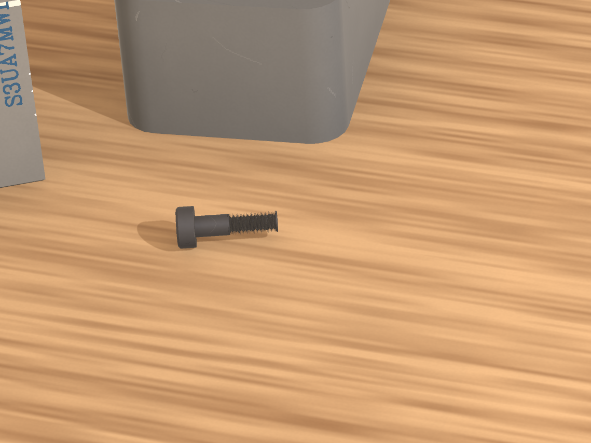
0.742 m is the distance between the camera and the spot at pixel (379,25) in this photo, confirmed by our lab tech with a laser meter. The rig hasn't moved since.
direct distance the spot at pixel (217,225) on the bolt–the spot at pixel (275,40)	0.059 m
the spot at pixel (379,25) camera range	0.742 m
